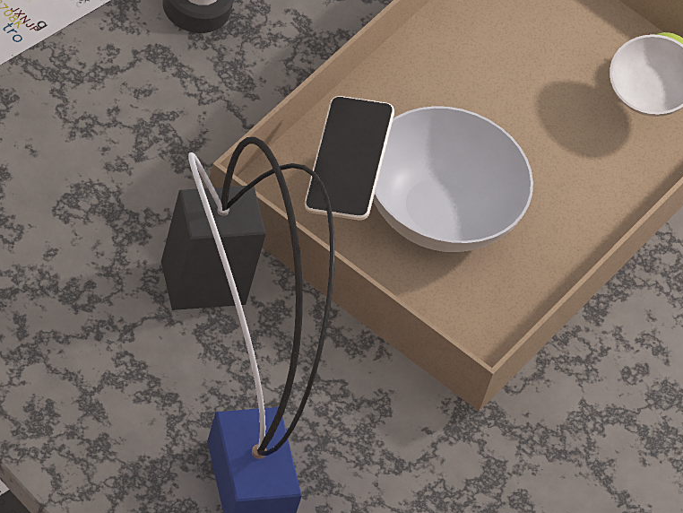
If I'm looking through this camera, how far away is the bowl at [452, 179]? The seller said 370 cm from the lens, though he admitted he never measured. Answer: 503 cm or so.
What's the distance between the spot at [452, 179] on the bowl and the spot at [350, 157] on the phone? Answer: About 15 cm.
